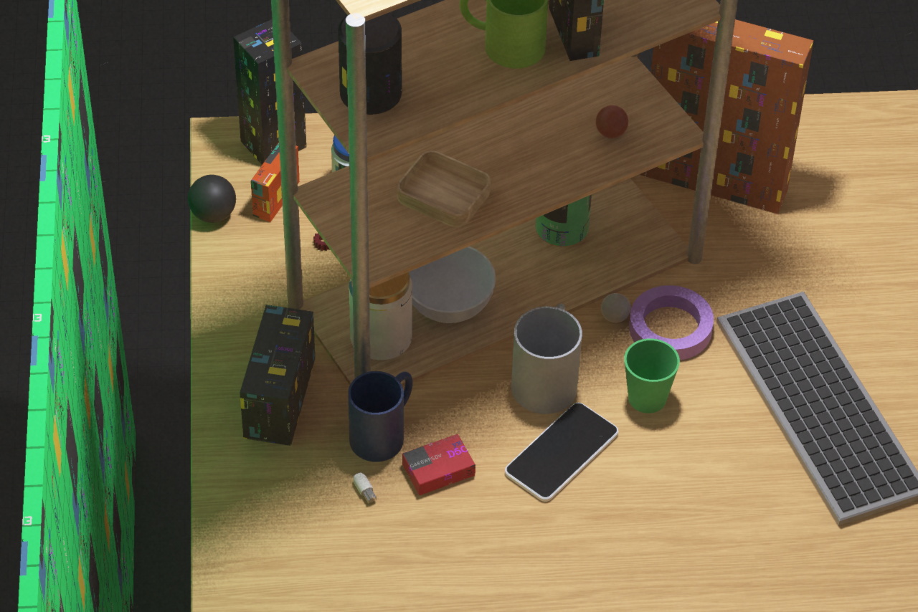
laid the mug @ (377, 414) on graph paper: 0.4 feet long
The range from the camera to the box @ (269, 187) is 11.7 feet.
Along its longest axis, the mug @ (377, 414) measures 0.4 feet.
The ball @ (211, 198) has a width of 0.2 feet.
